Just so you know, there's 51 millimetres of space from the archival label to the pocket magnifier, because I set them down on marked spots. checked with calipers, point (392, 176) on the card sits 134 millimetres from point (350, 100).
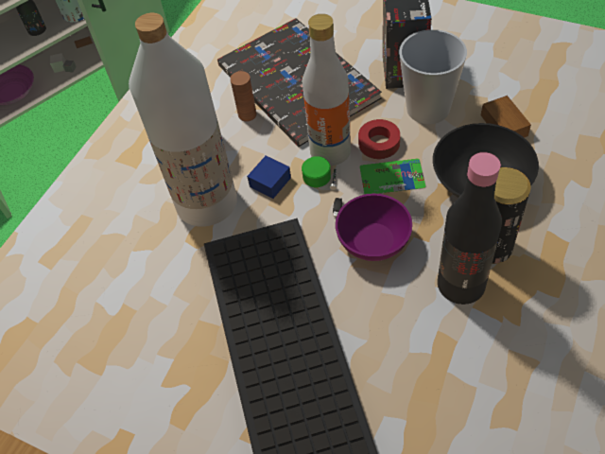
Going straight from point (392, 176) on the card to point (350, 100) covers 134 millimetres.
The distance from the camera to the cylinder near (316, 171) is 875 millimetres.
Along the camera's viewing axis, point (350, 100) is 951 millimetres out.
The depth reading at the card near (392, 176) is 886 millimetres.
